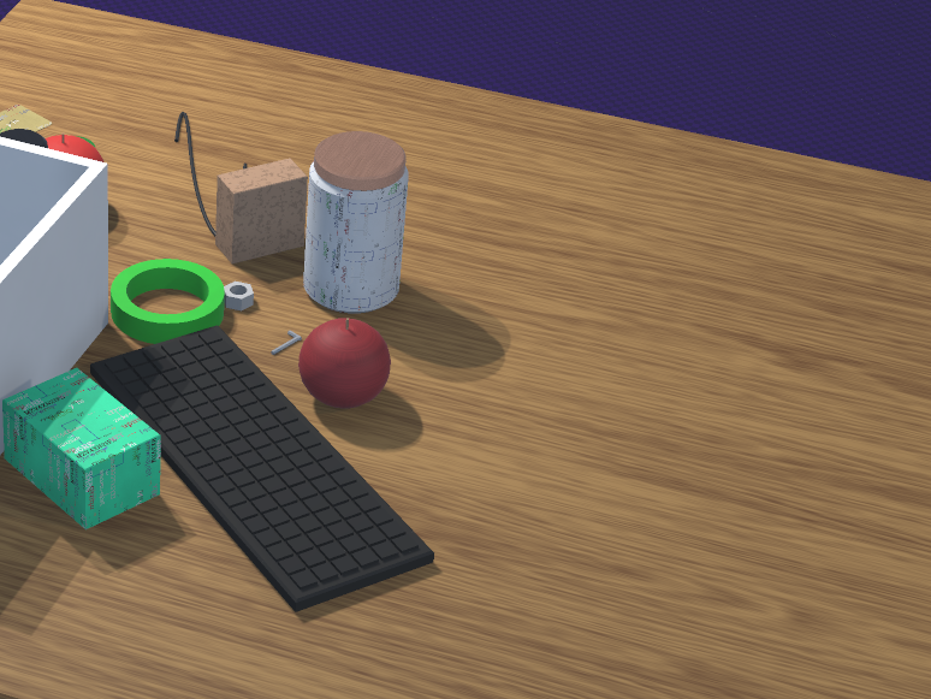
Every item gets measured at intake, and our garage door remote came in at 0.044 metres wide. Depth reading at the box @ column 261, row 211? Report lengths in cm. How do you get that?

Real size ≈ 8.7 cm
Edges: (216, 221), (305, 200)
Apparent size = √((305 - 216)² + (221 - 200)²) = 91 px
Focal length ≈ 2450 px
Depth = focal length × real size / apparent size = 2450 × 8.7 / 91 = 234.2 cm
